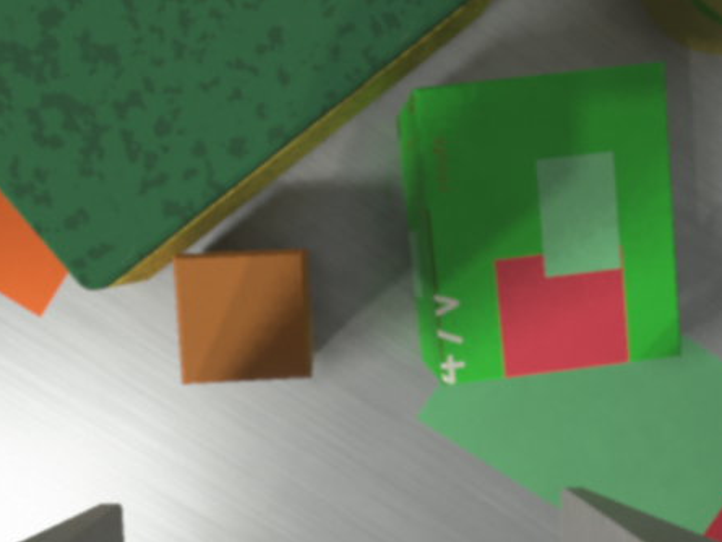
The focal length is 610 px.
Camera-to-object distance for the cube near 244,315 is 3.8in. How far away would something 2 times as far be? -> It works out to 7.6in.
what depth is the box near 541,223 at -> Along the camera's viewing axis, the box near 541,223 is 3.8in out.
